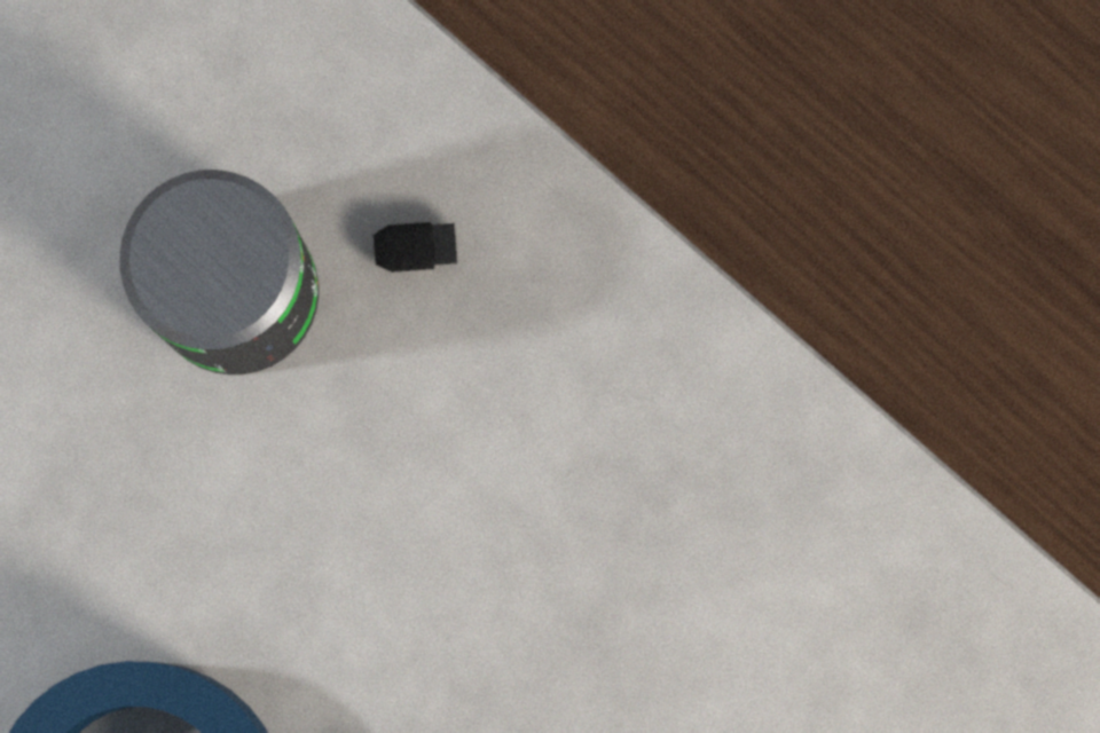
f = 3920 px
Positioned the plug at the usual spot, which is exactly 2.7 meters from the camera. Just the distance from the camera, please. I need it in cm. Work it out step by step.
Distance from the camera ≈ 270.0 cm (your figure)
Answer: 270.0 cm
